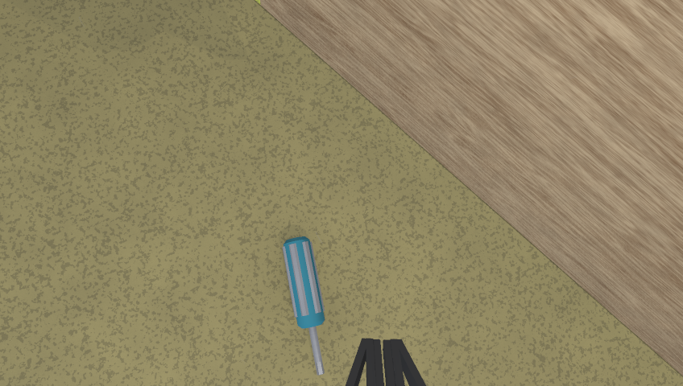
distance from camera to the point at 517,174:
990 millimeters
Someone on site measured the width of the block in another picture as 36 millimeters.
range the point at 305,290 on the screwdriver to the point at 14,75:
318 millimeters
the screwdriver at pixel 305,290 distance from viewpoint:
373 millimeters
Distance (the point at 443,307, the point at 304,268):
131 millimeters
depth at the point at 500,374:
400 millimeters
